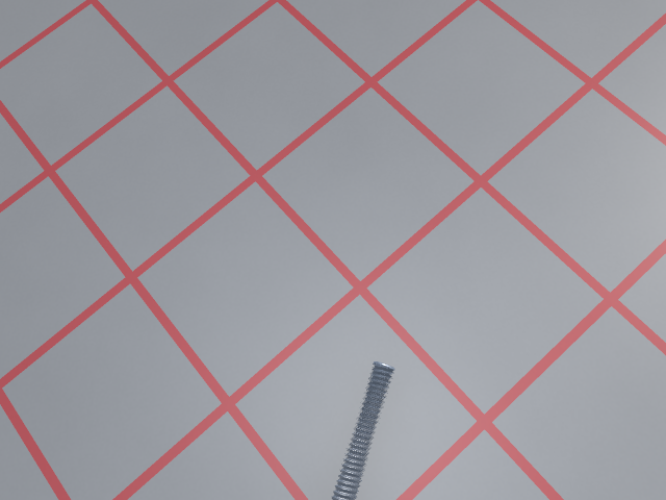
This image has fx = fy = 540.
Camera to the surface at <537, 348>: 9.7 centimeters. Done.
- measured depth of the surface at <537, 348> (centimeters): 9.7
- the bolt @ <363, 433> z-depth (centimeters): 9
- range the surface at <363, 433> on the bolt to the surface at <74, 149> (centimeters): 8.6
